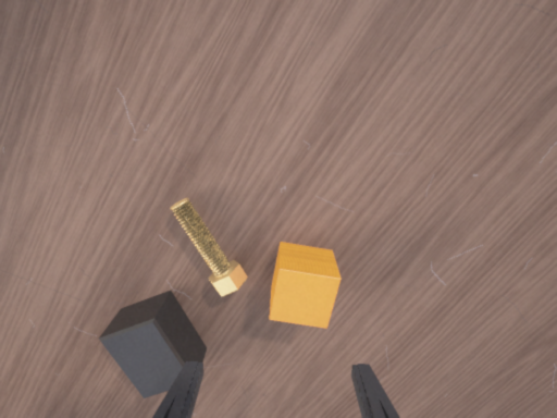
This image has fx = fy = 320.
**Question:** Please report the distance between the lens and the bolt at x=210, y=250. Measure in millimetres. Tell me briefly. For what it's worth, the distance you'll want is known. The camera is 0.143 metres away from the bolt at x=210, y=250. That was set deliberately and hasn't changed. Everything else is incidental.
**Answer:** According to the information above, 143 mm.

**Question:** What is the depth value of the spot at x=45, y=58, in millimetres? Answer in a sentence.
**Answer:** That's 126 mm.

